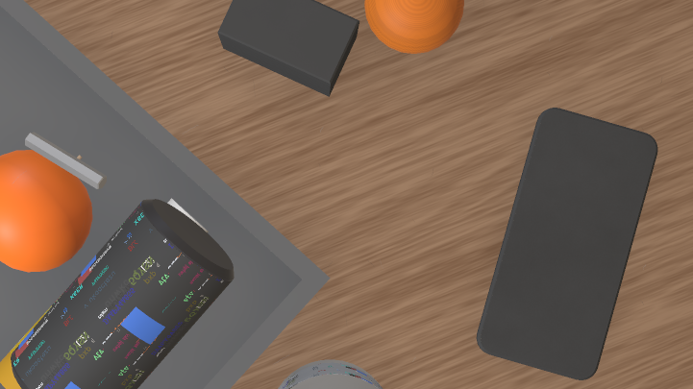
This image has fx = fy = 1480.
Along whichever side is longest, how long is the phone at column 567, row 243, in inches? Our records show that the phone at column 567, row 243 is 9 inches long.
9 inches.
